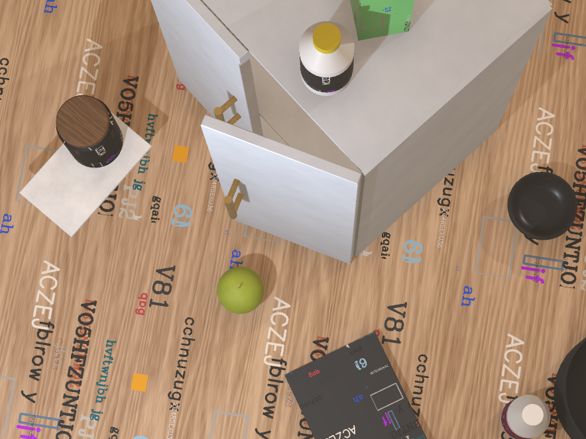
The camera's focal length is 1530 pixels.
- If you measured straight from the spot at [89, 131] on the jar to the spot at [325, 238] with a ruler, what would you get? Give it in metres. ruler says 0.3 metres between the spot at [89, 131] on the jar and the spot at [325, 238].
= 0.3
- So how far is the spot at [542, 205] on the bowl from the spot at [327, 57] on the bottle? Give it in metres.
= 0.64
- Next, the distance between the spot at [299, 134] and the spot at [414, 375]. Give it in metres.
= 0.38
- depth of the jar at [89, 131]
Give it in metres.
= 1.76
